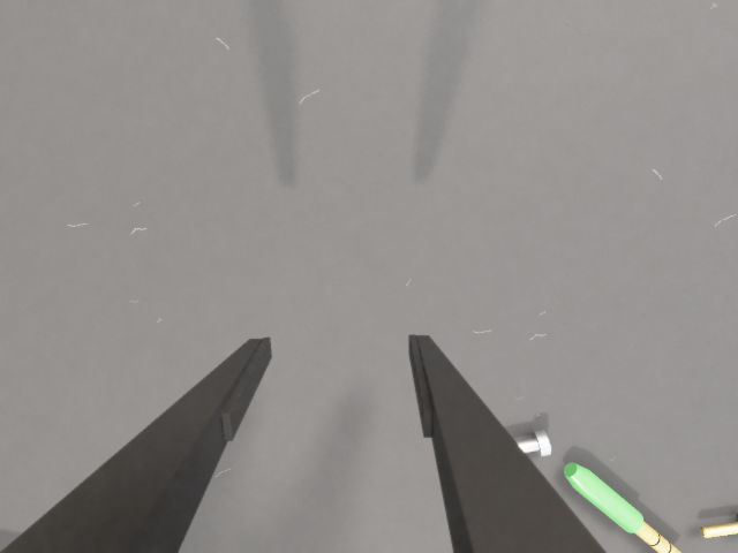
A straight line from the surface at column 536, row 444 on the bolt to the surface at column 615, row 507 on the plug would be 4.3 cm long.
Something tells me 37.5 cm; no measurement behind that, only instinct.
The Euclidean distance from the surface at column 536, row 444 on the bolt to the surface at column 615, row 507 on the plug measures 4.3 cm.
